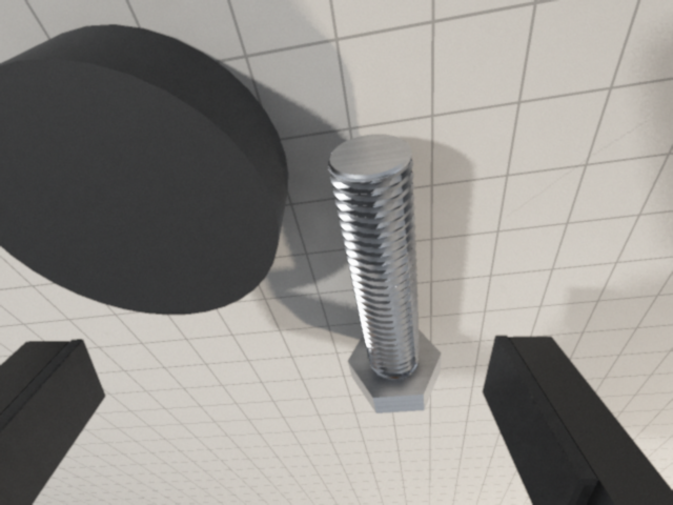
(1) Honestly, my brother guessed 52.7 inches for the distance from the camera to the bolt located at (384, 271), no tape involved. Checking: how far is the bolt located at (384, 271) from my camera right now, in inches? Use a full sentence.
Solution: The camera sees the bolt located at (384, 271) at a depth of 3.1 inches.
